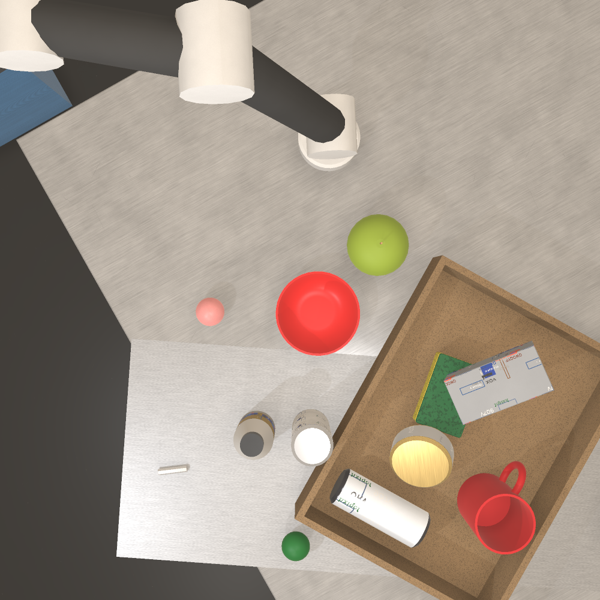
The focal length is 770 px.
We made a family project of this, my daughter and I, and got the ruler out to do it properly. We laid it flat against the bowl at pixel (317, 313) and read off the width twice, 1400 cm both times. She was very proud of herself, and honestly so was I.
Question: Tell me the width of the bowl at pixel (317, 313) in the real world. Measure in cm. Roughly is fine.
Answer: About 12 cm, going by the photo. Is 1400 cm a typo?

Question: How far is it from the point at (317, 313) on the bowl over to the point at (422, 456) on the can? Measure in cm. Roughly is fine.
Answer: It's about 24 cm.

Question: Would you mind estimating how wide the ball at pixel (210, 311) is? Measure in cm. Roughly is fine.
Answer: About 4 cm across.

